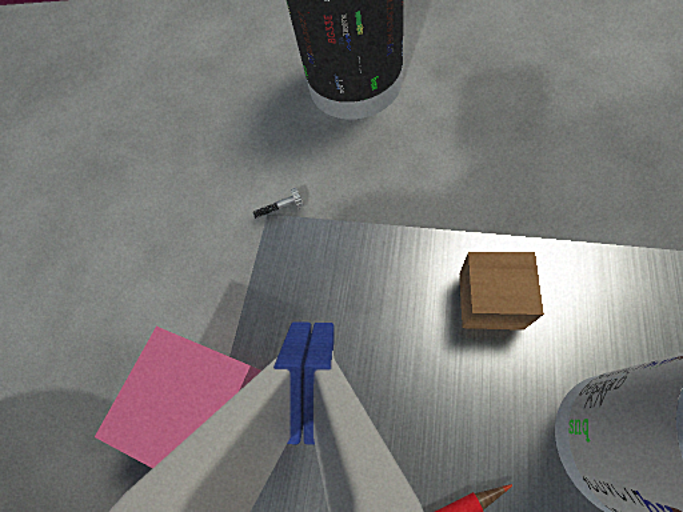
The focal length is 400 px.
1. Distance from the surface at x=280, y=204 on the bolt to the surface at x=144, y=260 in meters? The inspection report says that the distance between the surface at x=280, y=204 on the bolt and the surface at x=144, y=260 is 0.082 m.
0.082 m
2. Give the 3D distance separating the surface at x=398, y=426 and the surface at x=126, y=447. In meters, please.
Approx. 0.105 m
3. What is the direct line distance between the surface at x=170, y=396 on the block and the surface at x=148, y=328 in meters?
Approx. 0.071 m
